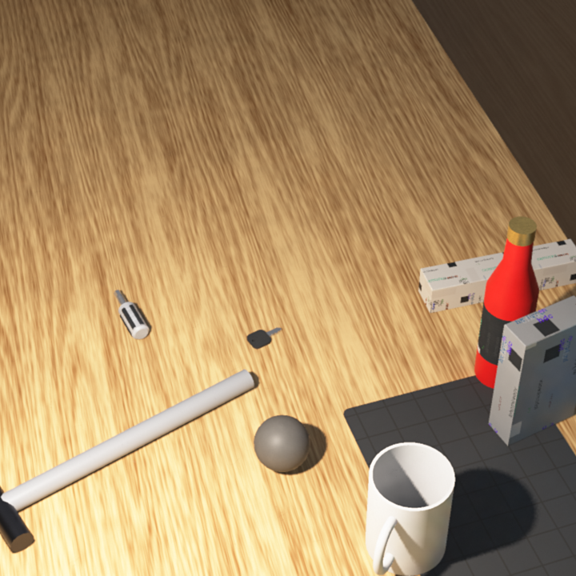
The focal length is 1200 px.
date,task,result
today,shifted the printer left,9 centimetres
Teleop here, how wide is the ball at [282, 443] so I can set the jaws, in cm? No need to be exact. 6
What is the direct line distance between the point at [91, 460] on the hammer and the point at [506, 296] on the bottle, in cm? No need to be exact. 50
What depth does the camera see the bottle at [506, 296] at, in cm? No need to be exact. 133
